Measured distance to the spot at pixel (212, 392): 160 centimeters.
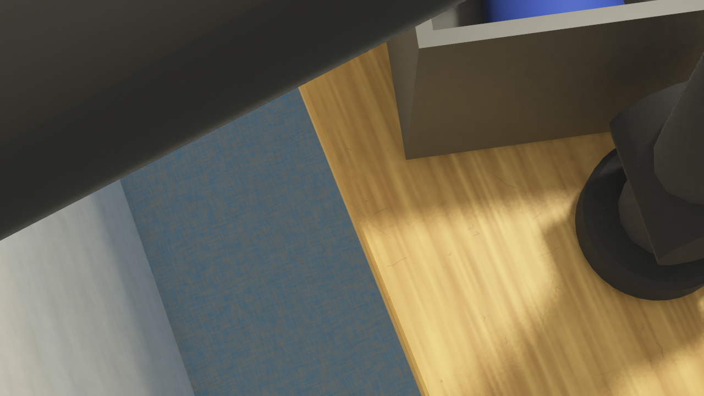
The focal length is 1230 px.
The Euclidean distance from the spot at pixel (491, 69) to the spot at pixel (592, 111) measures 11 centimeters.
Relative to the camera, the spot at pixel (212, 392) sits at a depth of 160 centimeters.
